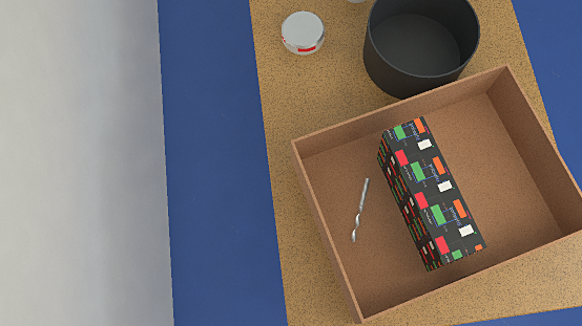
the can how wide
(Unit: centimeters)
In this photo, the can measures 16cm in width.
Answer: 16cm
